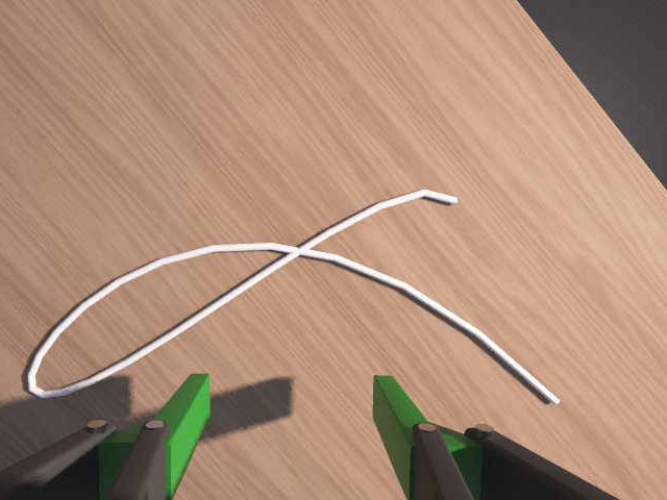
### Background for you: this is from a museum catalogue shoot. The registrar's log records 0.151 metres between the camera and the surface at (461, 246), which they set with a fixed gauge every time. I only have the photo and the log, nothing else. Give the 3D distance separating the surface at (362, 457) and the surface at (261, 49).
0.139 metres

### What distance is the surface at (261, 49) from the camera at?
0.14 metres

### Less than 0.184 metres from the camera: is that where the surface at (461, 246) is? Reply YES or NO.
YES

